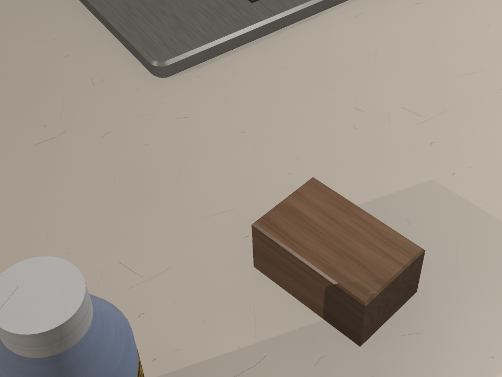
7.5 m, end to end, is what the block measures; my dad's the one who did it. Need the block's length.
About 7.5 cm, going by the photo. Is 7.5 m a typo?

